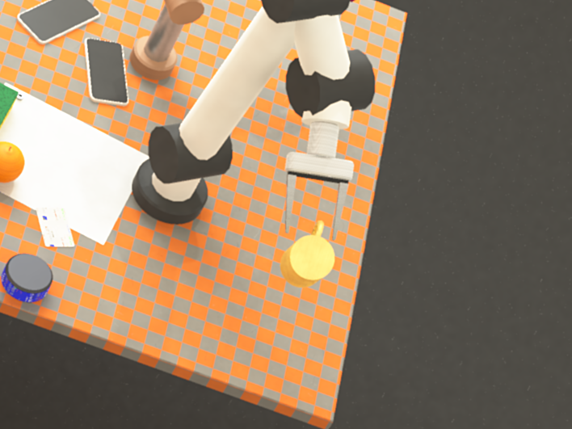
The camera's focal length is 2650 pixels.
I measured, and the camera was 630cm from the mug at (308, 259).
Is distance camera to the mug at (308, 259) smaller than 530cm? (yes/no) no
